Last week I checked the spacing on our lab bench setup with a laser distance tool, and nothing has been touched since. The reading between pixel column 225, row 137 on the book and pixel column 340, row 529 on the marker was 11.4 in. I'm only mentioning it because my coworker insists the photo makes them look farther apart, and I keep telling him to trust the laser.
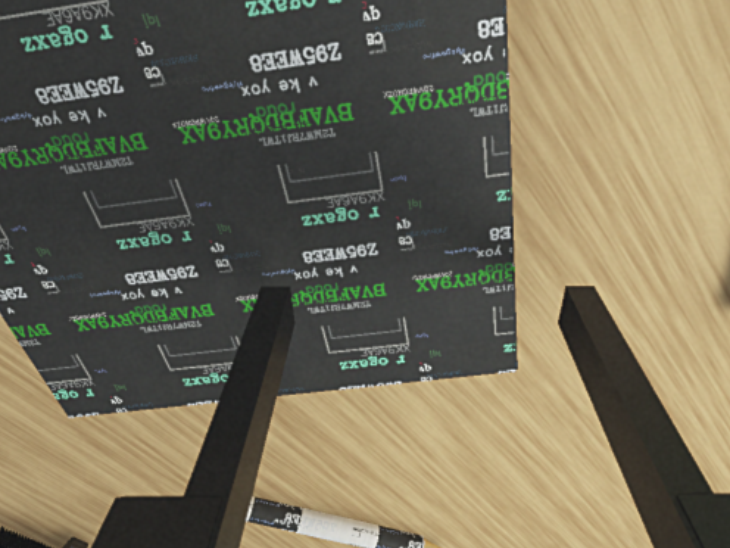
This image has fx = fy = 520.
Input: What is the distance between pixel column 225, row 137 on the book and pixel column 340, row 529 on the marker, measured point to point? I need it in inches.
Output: 11.4 in
